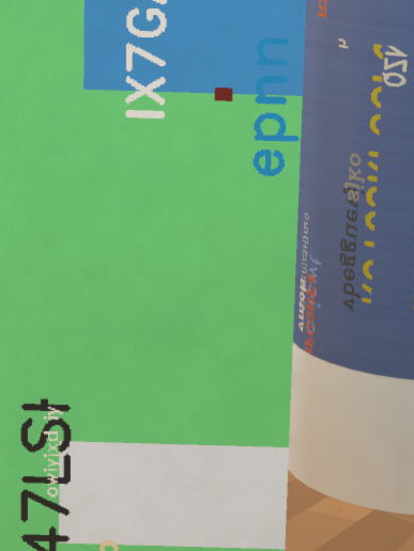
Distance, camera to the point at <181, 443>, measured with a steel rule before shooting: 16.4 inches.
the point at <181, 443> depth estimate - 16.4 inches
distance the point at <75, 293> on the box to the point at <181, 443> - 1.6 inches
